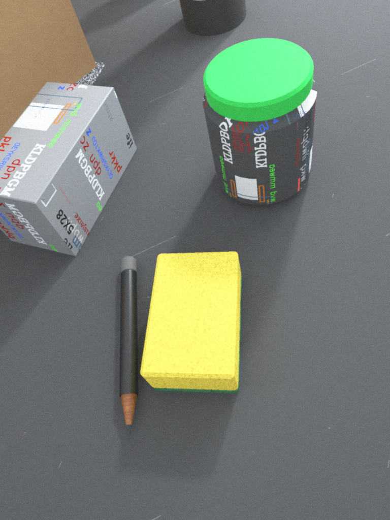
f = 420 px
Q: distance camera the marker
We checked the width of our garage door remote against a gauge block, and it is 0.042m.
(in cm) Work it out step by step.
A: Actual size ~ 1.2 cm
Edges: (120, 346), (137, 346)
Size in pixels = 137 - 120 = 17 px
Distance = focal length * actual size / size in pixels = 420 * 1.2 / 17 = 29.6 cm
